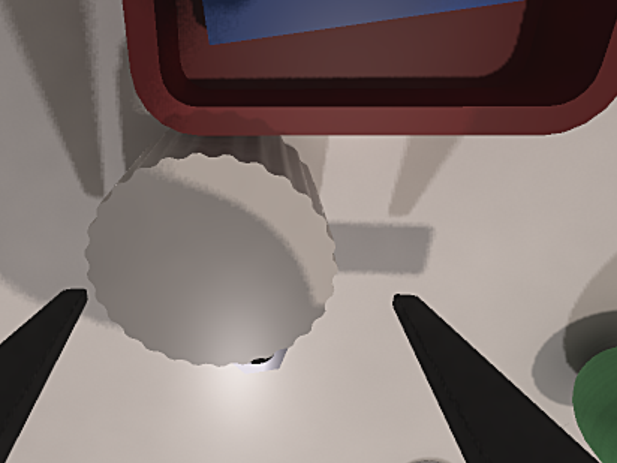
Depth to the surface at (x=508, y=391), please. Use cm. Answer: about 9.1 cm
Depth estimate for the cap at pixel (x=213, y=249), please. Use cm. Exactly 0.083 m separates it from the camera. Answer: 8.3 cm
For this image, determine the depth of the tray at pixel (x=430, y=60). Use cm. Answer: about 9.6 cm
